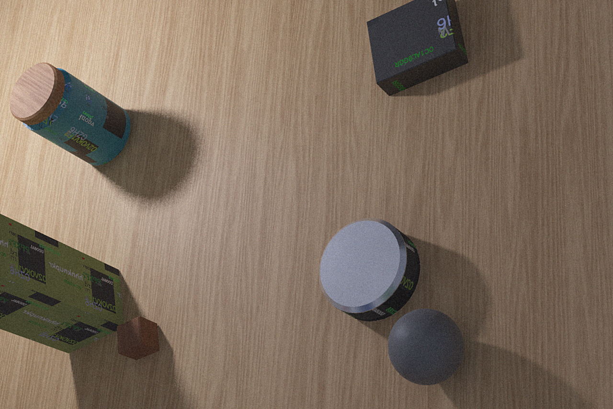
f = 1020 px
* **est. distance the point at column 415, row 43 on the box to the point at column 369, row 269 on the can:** 22 centimetres.
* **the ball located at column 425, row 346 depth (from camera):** 78 centimetres.
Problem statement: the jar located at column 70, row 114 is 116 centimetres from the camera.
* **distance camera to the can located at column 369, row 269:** 94 centimetres.
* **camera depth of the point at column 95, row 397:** 111 centimetres.
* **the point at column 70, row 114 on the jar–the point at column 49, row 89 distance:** 4 centimetres.
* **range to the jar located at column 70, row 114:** 116 centimetres.
